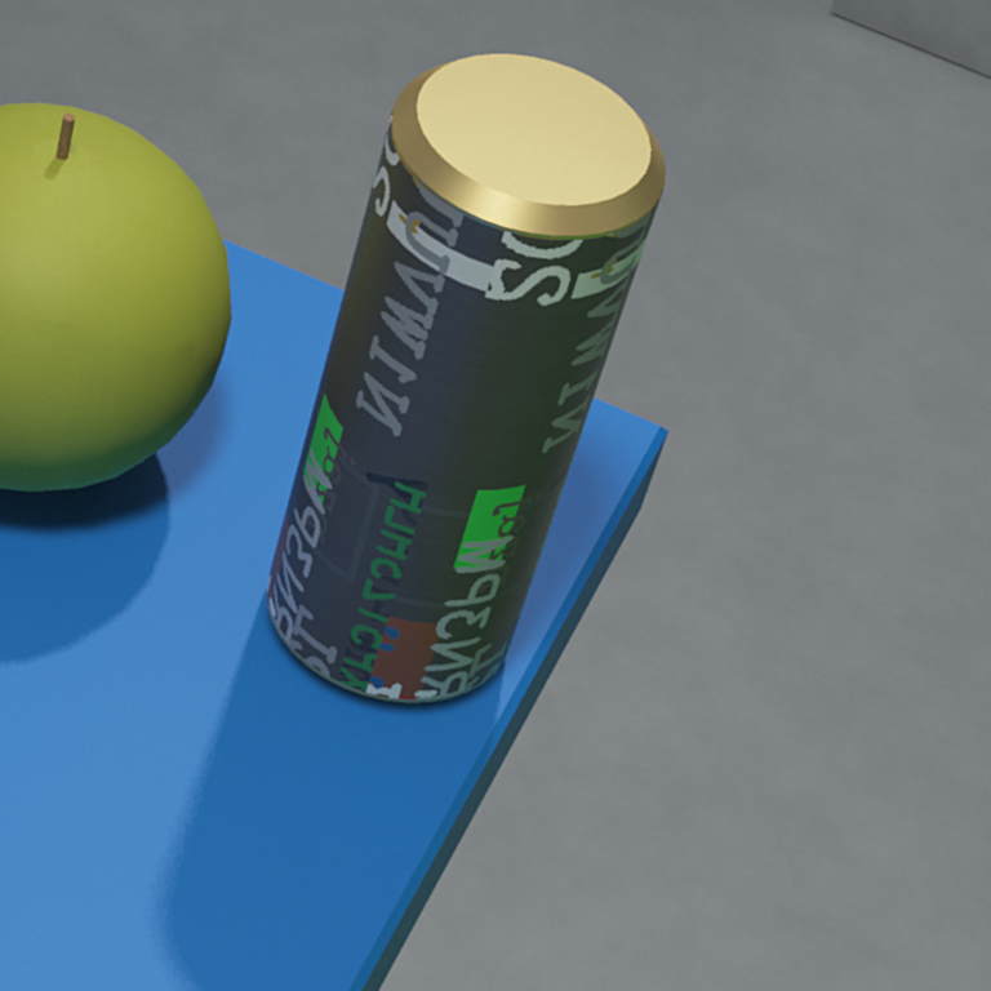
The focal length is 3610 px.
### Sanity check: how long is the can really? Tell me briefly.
Along its longest axis, the can measures 5.4 inches.

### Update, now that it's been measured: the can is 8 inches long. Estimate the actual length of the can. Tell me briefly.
The longest visible dimension of the can is 8 inches.

